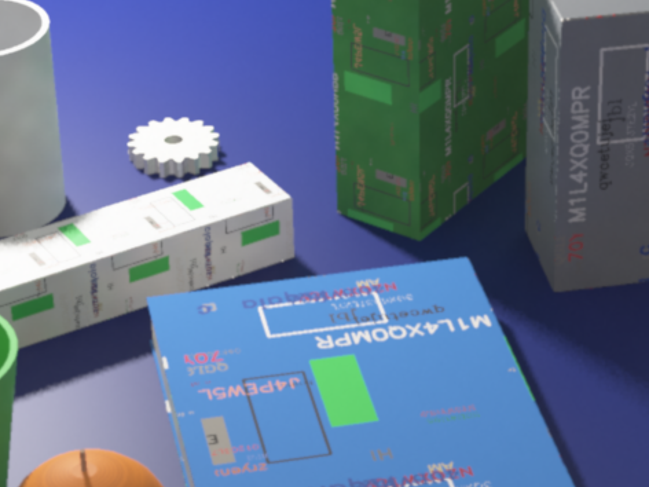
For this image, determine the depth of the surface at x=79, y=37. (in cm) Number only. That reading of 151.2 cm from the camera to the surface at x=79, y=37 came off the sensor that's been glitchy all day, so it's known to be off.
157.7
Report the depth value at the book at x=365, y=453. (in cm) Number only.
115.2
